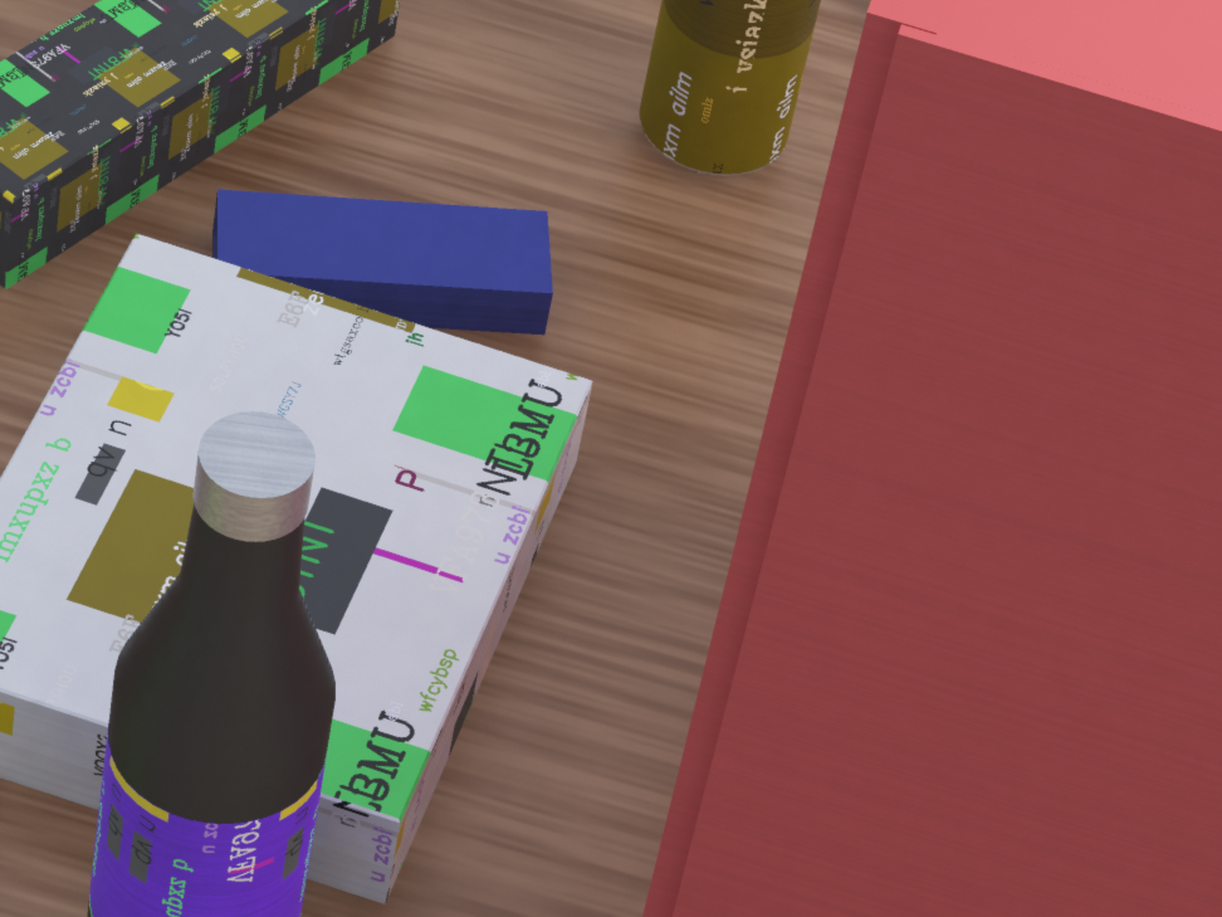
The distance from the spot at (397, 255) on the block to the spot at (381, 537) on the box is 0.15 m.
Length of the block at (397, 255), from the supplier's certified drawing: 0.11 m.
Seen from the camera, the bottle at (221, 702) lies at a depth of 1.25 m.
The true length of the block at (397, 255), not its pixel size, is 0.11 m.
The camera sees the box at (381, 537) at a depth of 1.46 m.
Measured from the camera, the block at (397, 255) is 1.57 m away.
